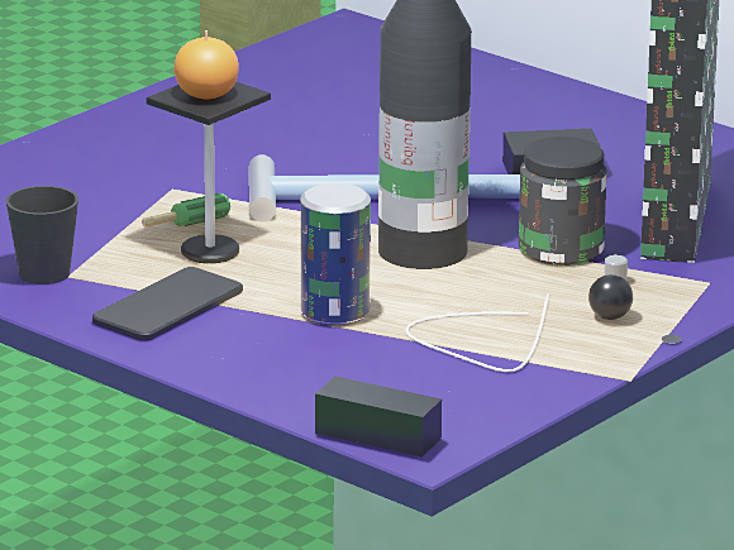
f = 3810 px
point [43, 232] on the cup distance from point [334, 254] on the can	0.3 m
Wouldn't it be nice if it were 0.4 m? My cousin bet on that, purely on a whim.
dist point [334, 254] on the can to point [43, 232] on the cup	0.3 m
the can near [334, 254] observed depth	3.6 m
